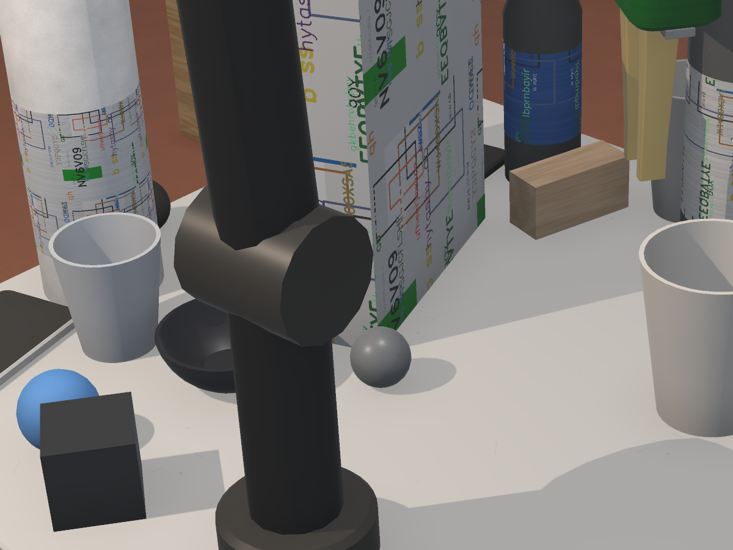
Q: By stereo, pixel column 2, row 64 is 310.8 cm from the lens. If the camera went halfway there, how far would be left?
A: 155.4 cm
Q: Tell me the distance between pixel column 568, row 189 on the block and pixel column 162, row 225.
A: 27.7 cm
